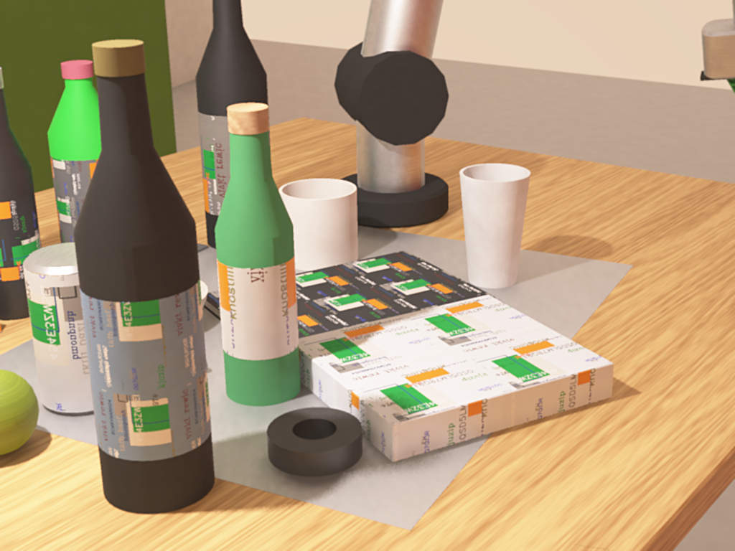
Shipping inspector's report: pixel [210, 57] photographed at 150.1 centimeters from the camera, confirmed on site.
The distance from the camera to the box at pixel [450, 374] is 110 centimeters.
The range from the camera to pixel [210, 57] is 150.1 centimeters.
